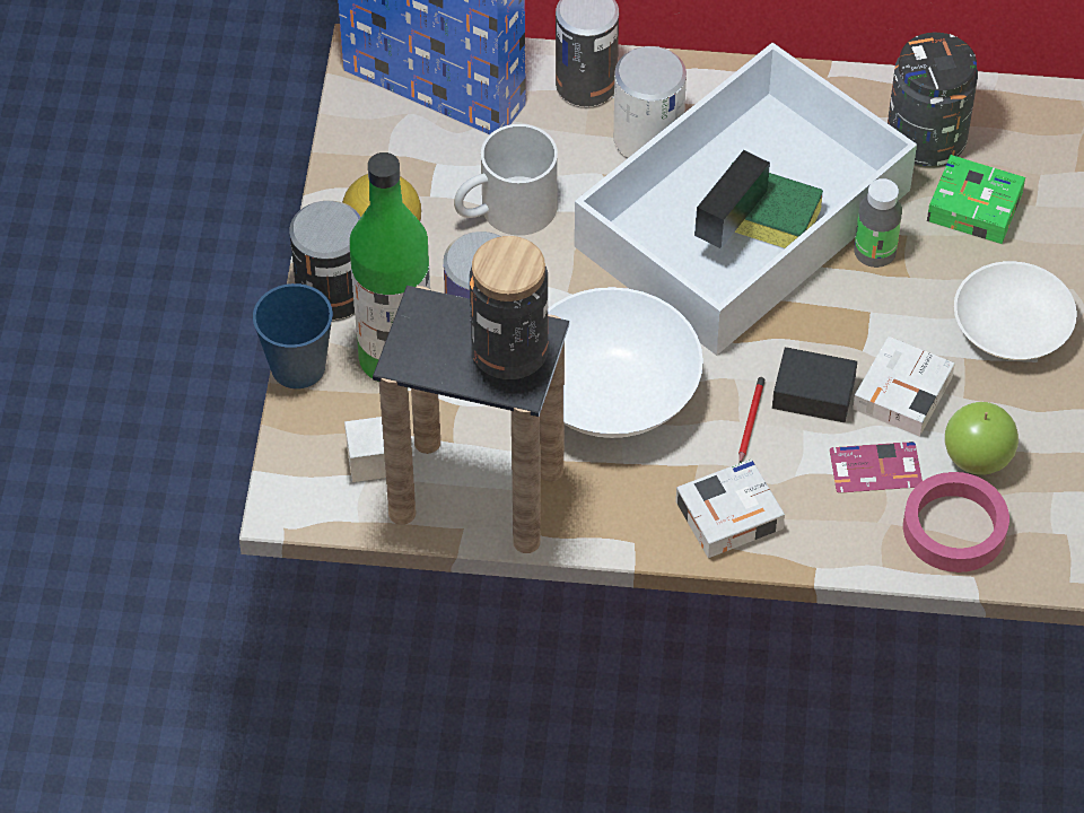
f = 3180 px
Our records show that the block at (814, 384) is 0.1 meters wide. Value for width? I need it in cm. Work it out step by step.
Physical size = 10.0 cm (given)
So the width is 10.0 cm.
